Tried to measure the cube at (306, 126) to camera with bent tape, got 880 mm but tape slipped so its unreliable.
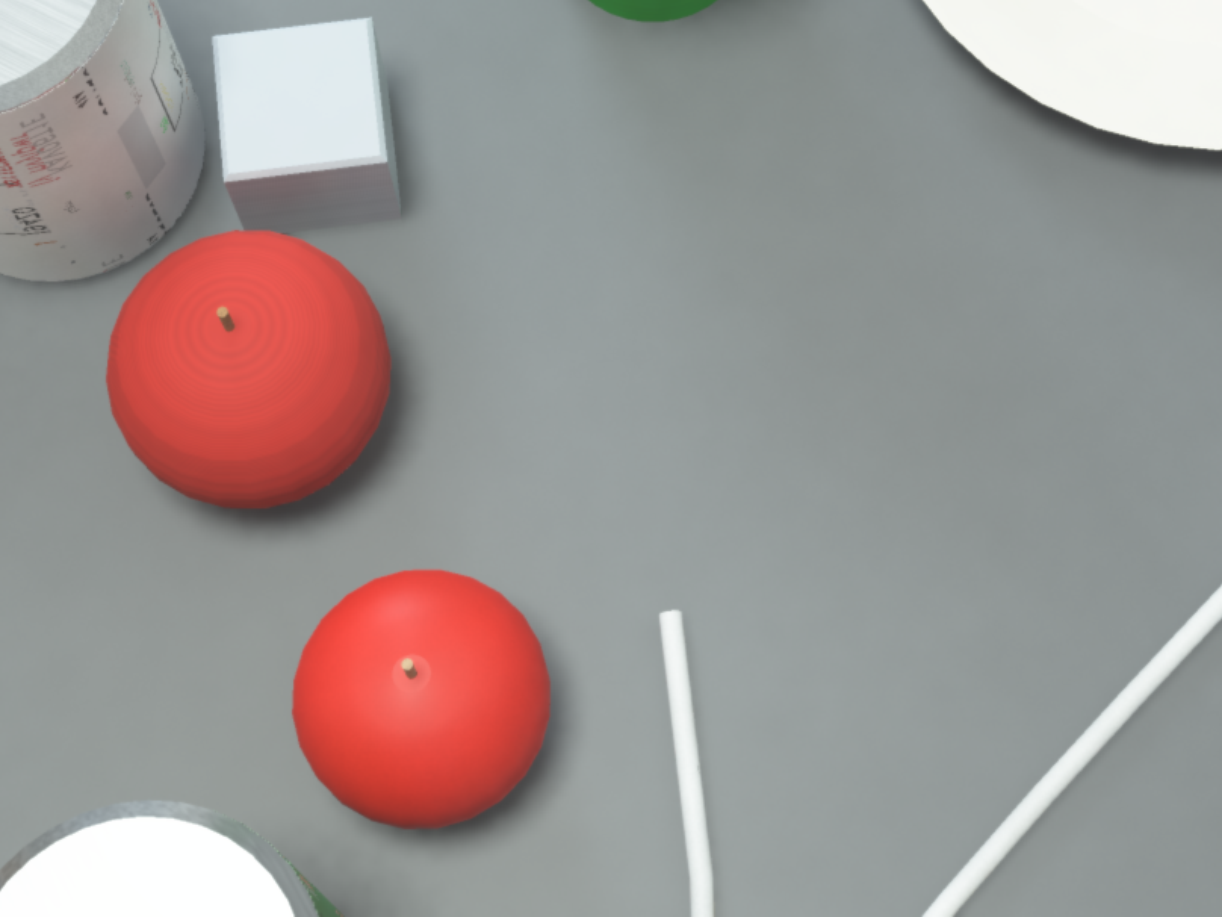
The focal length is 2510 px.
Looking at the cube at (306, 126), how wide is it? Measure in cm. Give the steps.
Depth ~ 62.4 cm
Edge pixels: (222, 137), (390, 117)
Apparent span = sqrt((390 - 222)**2 + (137 - 117)**2) = 169 px
Physical span = depth * apparent span / focal length = 62.4 * 169 / 2510 = 4.2 cm
